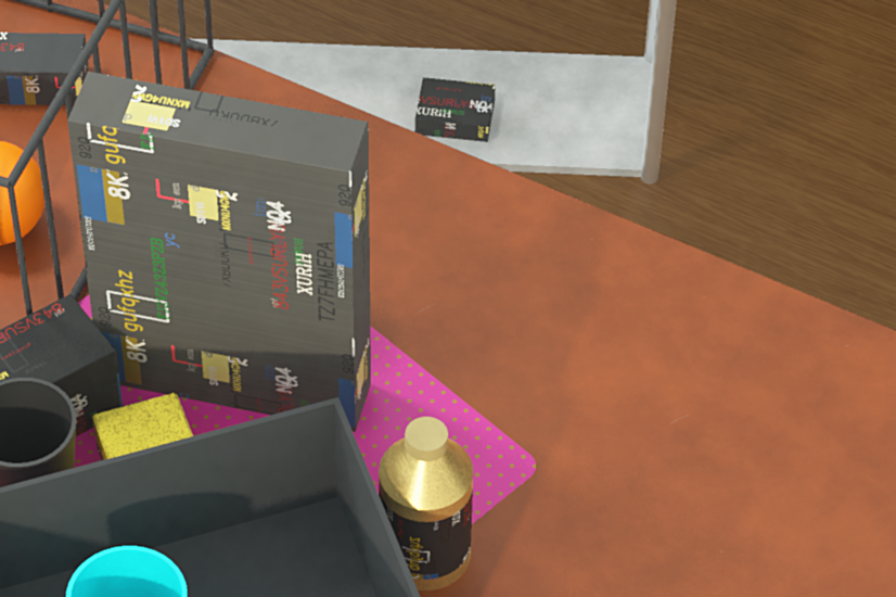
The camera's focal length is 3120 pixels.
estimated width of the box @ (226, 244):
0.7 feet
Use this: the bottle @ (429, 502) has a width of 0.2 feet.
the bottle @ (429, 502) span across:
0.2 feet
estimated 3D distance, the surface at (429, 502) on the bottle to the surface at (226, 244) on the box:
0.7 feet
